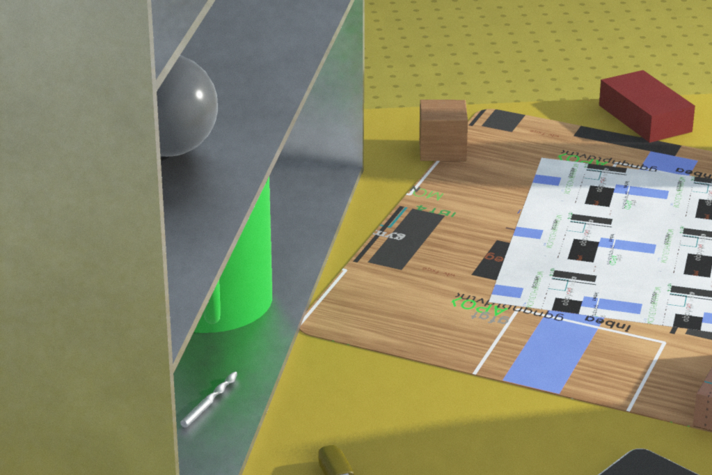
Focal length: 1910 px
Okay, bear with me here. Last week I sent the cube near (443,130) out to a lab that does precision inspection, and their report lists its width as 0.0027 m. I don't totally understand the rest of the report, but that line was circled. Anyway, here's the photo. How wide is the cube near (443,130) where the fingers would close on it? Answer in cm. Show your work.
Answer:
0.0027 m can't be right, so I'll go by the picture.
Distance ≈ 141.5 cm
Opposite edges: (420, 130), (467, 130)
Apparent span = 467 - 420 = 47 px
Real span = distance × apparent span / focal length = 141.5 × 47 / 1910 = 3.5 cm
